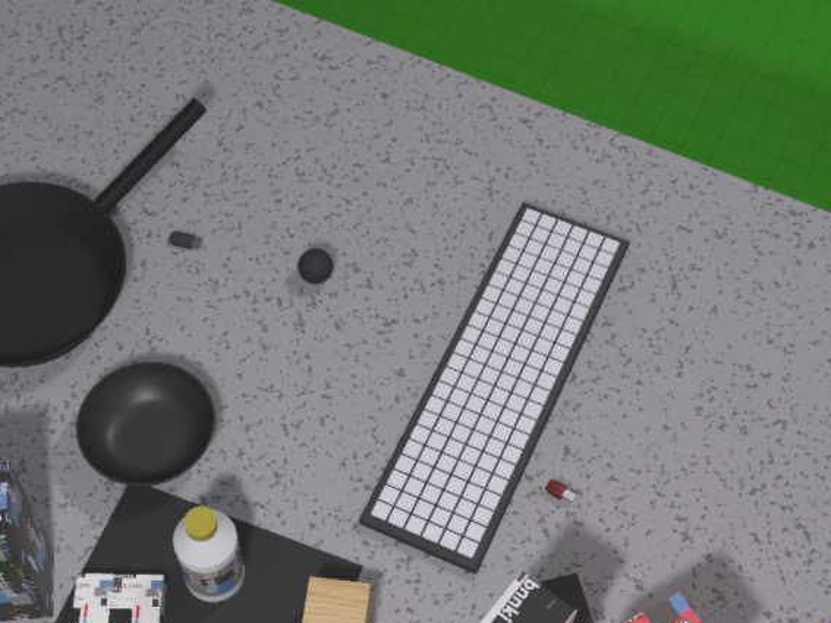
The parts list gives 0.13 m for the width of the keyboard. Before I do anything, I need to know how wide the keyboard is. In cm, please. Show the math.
Real size = 13.0 cm (from the question)
Answer: 13.0 cm
